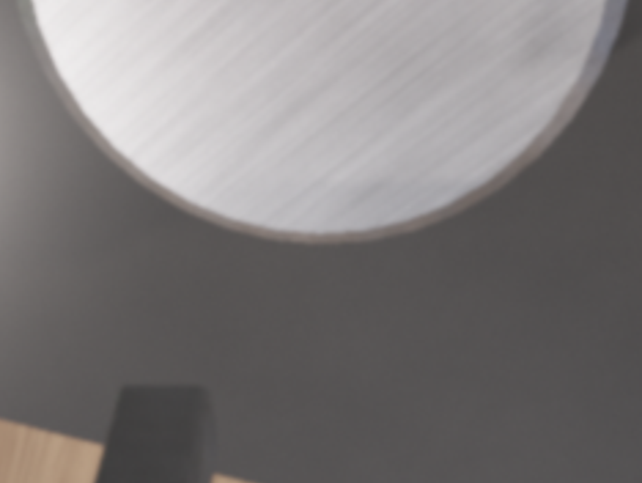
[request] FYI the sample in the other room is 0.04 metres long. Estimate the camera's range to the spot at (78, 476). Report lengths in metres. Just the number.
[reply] 0.214
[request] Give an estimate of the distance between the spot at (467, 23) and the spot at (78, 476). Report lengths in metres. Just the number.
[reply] 0.146
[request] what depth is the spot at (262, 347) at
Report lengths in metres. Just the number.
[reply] 0.192
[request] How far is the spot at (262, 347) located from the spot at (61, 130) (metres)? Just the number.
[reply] 0.06
